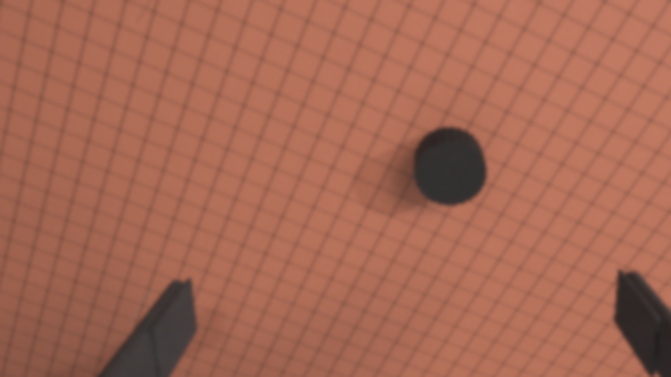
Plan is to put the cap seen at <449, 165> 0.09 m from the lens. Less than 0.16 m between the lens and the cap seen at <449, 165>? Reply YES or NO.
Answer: NO
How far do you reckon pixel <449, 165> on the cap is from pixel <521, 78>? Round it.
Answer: 0.04 m
